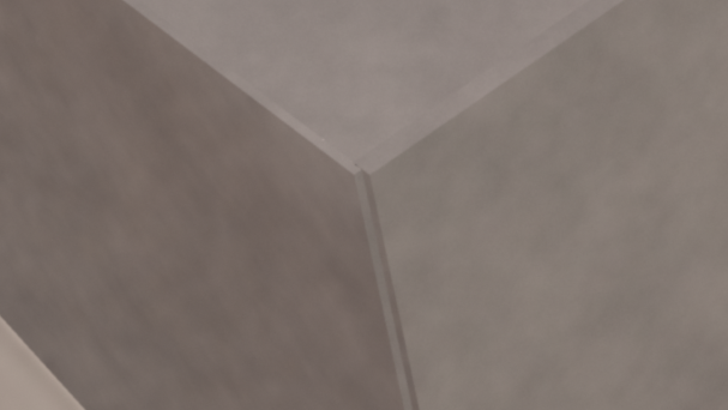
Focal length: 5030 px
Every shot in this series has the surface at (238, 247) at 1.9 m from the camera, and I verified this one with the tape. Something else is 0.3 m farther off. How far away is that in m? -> 2.2 m
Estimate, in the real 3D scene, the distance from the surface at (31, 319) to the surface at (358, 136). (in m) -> 0.39 m
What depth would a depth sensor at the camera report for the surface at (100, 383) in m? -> 2.12 m
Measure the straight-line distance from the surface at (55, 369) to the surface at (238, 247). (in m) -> 0.27 m
